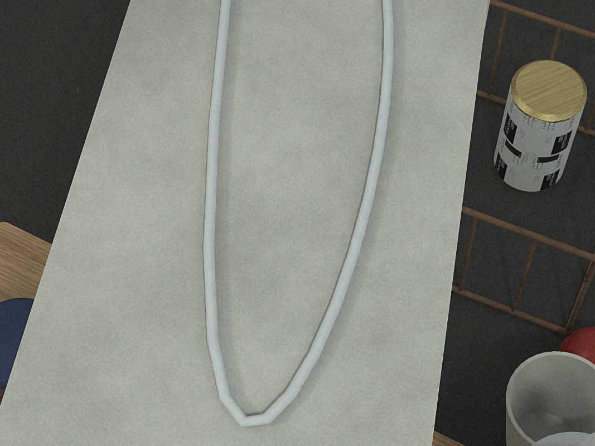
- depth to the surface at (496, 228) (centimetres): 110.7
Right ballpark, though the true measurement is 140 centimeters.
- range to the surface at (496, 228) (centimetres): 140
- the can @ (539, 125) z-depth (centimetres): 130.4
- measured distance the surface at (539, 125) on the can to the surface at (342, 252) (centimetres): 76.5
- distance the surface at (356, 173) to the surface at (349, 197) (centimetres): 1.5
